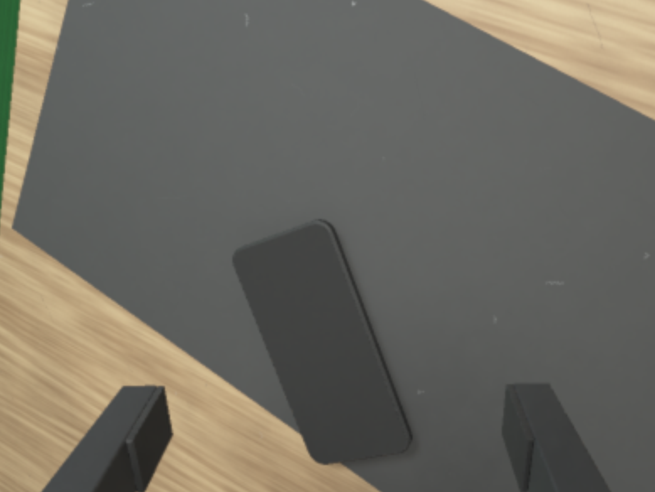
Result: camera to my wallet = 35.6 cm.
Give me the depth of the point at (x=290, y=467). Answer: 40.3 cm
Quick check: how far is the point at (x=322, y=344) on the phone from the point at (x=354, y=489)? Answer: 11.2 cm
